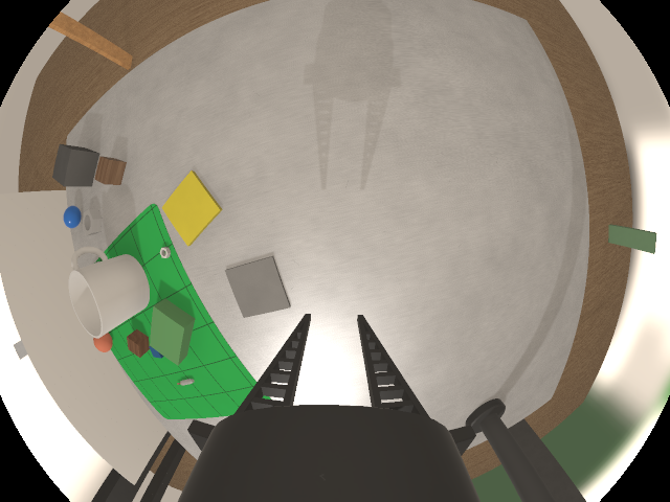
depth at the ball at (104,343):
9 in.
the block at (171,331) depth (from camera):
9 in.
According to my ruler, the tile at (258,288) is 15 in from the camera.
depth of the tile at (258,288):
15 in.
